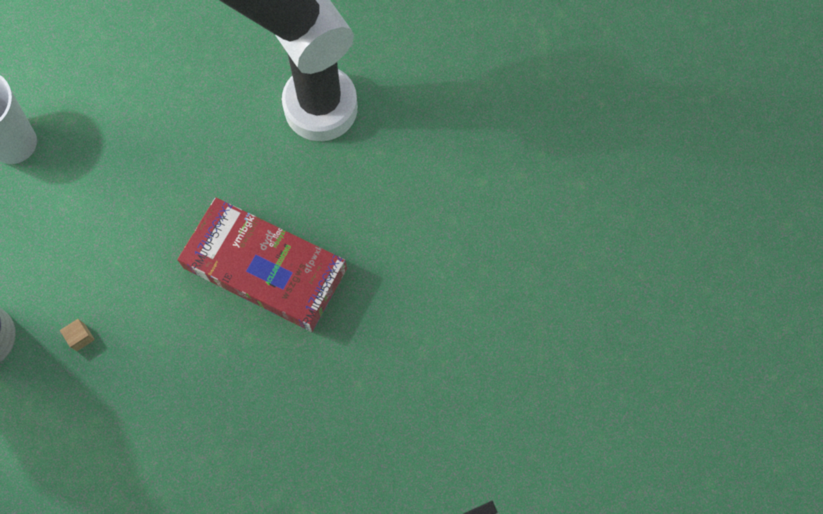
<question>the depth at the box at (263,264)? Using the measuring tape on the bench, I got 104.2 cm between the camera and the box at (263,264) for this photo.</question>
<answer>104.2 cm</answer>
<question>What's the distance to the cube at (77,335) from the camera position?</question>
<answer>102.6 cm</answer>
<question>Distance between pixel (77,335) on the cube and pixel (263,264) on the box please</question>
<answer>22 cm</answer>
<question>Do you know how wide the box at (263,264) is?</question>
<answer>9 cm</answer>
